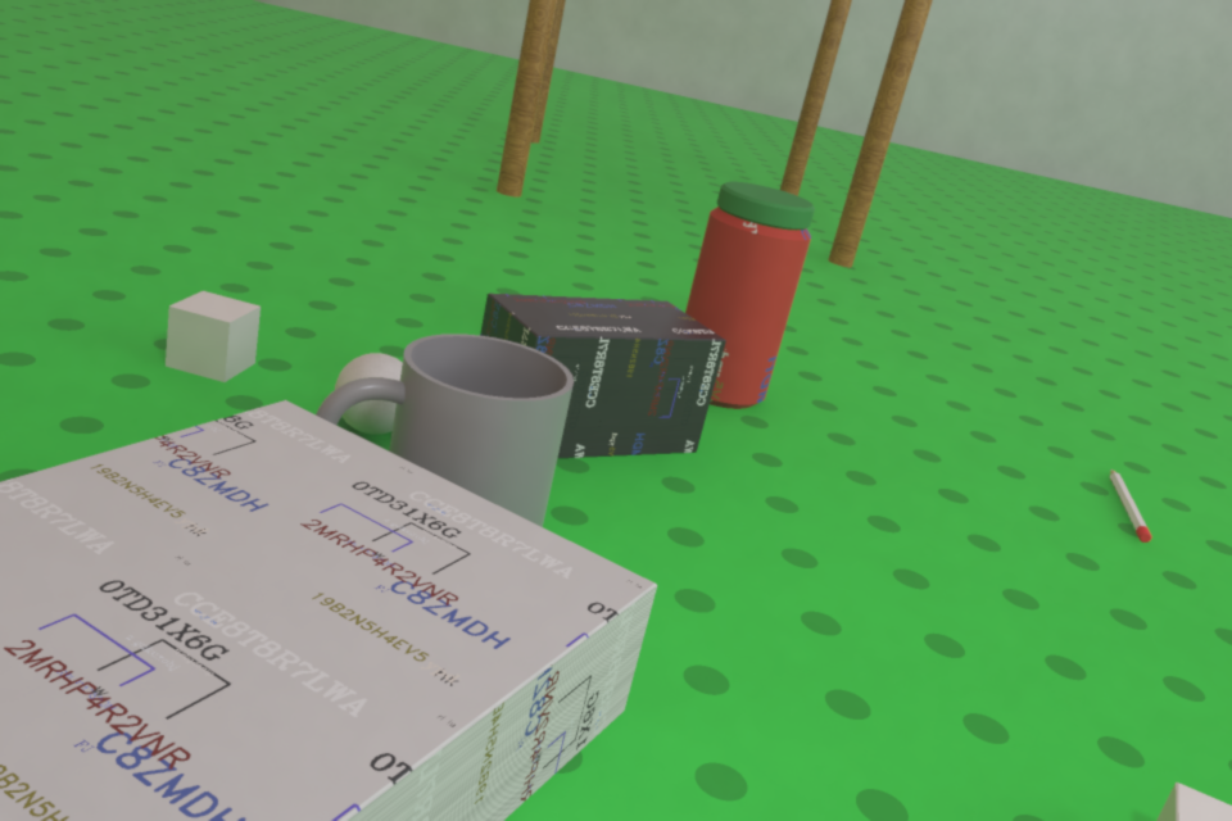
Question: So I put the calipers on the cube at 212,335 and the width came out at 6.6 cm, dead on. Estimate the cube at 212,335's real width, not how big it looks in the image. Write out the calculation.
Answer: Physical size = 6.6 cm (from the question)
Answer: 6.6 cm
